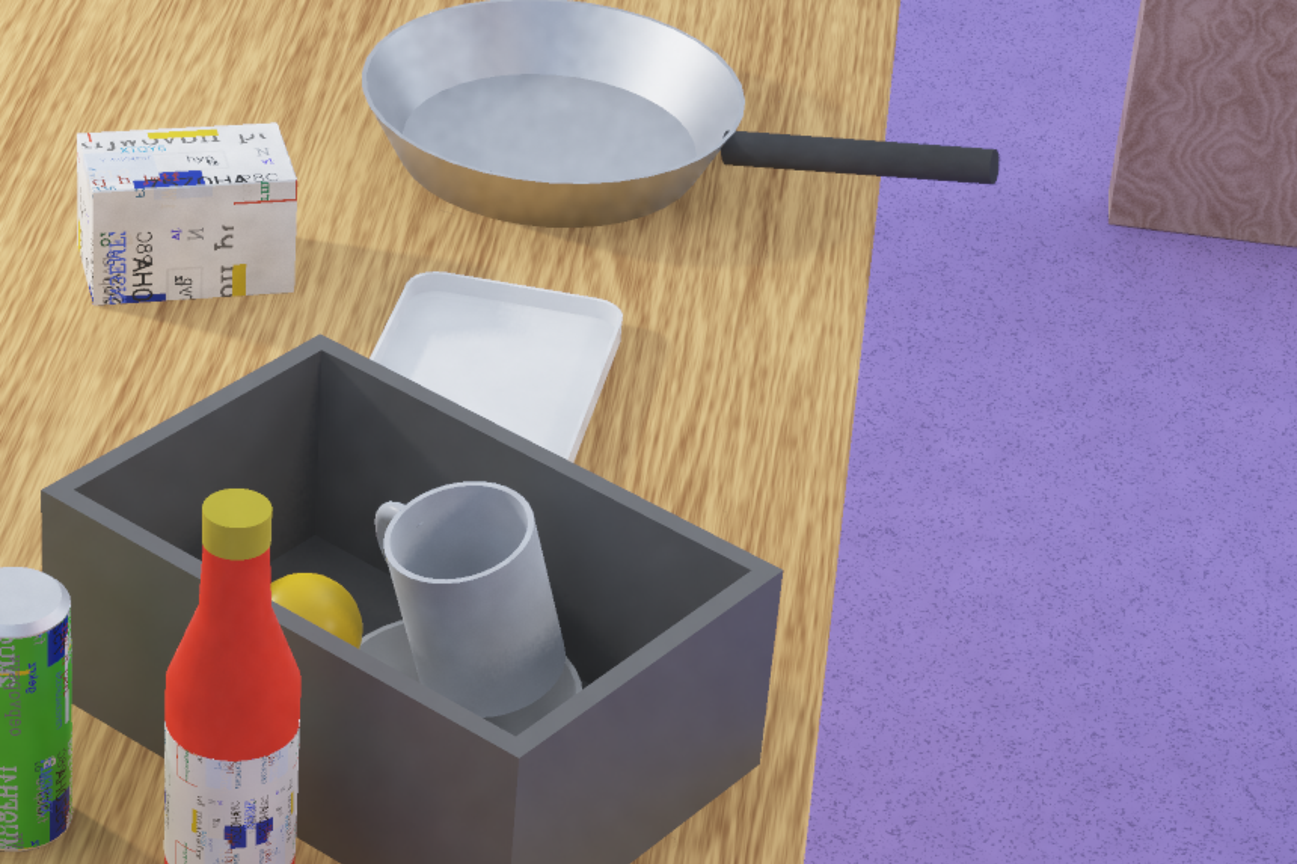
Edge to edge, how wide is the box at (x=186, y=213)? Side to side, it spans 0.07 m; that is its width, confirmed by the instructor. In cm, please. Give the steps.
True span = 7.0 cm (given)
So the width is 7.0 cm.
